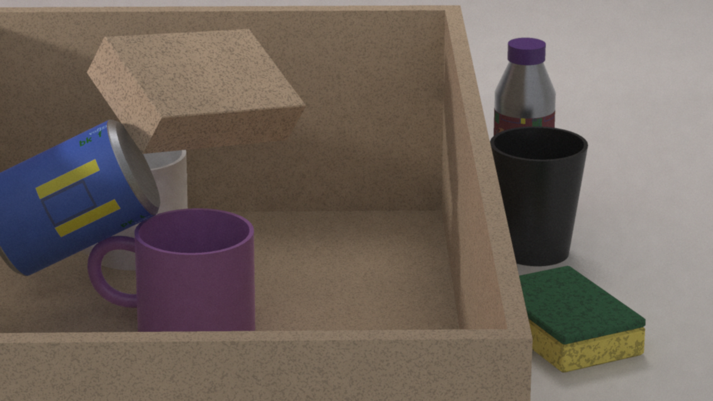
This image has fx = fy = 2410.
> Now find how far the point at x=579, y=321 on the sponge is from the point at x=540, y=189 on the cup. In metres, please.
Around 0.15 m.
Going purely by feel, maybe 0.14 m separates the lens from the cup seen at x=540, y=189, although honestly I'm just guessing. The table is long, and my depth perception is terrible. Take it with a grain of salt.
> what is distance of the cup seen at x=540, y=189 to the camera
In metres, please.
Around 1.79 m.
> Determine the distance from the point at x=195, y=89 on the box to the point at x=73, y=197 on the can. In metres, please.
Around 0.12 m.
